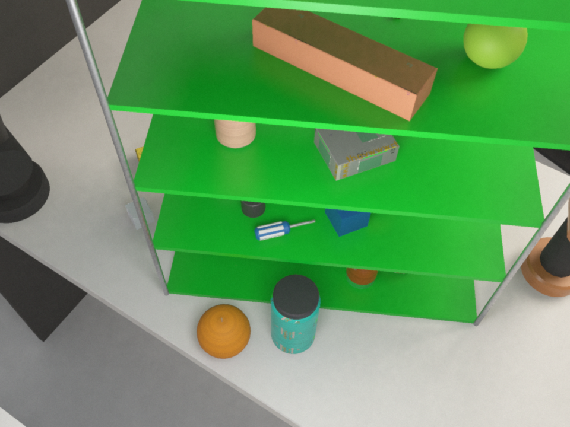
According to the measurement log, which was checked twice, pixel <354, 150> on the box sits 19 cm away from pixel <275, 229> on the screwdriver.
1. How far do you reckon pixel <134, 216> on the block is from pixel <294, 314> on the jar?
38 cm
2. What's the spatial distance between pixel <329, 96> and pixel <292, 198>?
16 cm
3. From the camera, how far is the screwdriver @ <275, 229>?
90 cm
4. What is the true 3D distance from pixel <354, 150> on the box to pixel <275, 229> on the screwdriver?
19 cm
